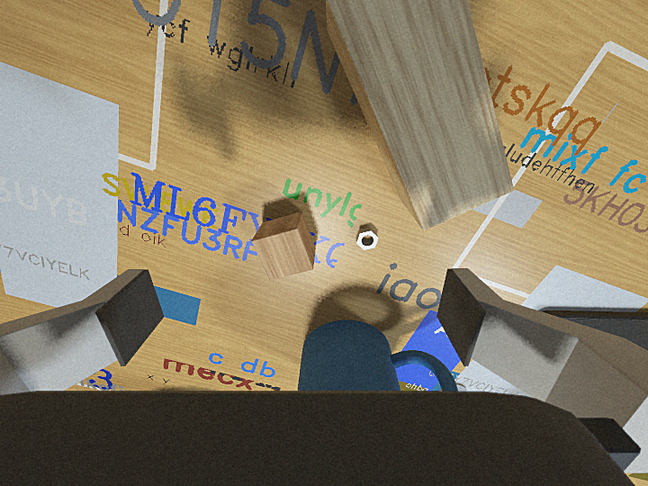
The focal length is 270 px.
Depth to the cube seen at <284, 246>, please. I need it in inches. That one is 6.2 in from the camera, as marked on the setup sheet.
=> The camera depth at the cube seen at <284, 246> is 6.2 in.
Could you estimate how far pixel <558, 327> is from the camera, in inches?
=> The depth of pixel <558, 327> is 2.6 in.
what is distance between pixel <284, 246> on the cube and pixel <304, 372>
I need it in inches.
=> Straight-line distance, pixel <284, 246> on the cube to pixel <304, 372>: 4 in.
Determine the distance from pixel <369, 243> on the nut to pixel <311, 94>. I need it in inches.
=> A straight line from pixel <369, 243> on the nut to pixel <311, 94> would be 3.8 in long.
